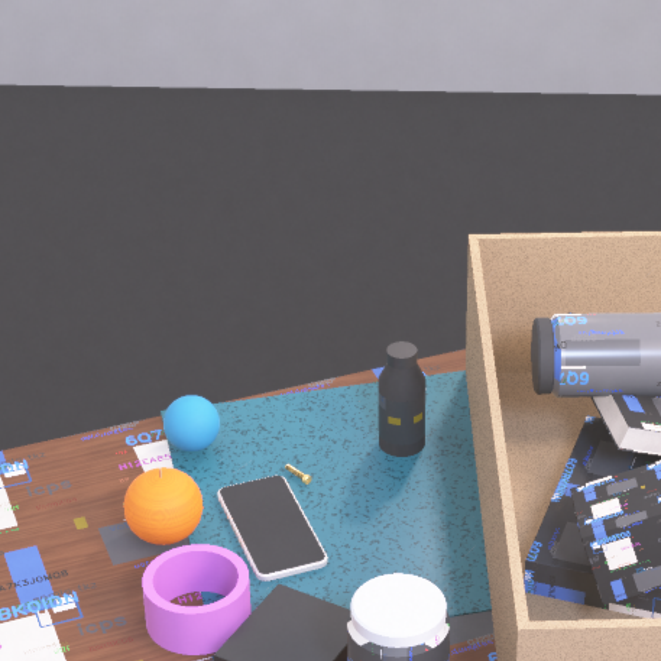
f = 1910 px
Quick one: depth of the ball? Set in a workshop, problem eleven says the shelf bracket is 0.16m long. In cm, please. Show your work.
Real size ≈ 5.5 cm
Opposite edges: (164, 423), (219, 423)
Size in pixels = 219 - 164 = 55 px
Depth = focal length · real size / size in pixels = 1910 · 5.5 / 55 = 191.0 cm
